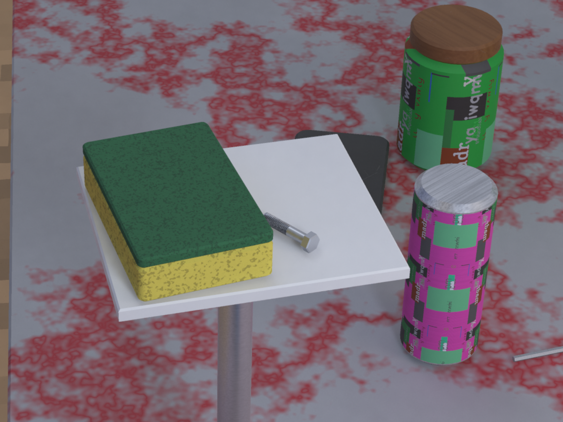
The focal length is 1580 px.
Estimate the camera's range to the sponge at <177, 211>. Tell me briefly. Relative to the camera, the sponge at <177, 211> sits at a depth of 78.2 cm.
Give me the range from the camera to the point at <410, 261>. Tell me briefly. The camera sees the point at <410, 261> at a depth of 102.7 cm.
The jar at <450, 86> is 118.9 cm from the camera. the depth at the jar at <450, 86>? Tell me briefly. The distance from the camera to the jar at <450, 86> is 118.9 cm.
